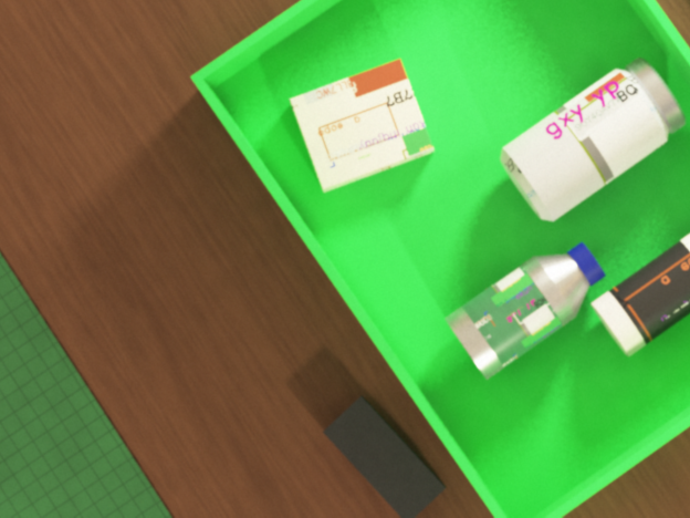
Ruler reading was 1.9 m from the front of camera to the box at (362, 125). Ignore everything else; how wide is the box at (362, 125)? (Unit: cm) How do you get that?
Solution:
Depth ≈ 190.0 cm (as stated)
Opposite edges: (306, 146), (417, 105)
Size in pixels = √((417 - 306)² + (146 - 105)²) = 118 px
Focal length ≈ 2630 px
Physical size = depth × size in pixels / focal length = 190.0 × 118 / 2630 = 8.5 cm
